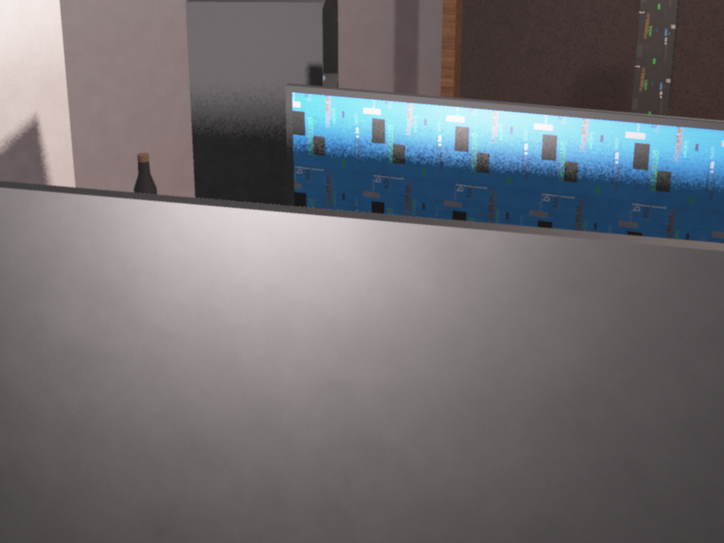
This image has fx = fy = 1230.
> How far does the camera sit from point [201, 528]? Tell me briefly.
128.6 cm, roughly.
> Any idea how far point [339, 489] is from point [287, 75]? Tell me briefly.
Around 57 cm.
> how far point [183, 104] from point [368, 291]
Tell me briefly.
It's about 376.1 cm.
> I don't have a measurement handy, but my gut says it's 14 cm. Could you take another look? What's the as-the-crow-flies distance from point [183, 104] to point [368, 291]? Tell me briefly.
~376.1 cm
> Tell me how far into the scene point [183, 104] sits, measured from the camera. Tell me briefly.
477.4 cm, roughly.
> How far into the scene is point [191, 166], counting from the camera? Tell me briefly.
Maybe 488.2 cm.
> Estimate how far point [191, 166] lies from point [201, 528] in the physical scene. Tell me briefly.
Approximately 369.7 cm.
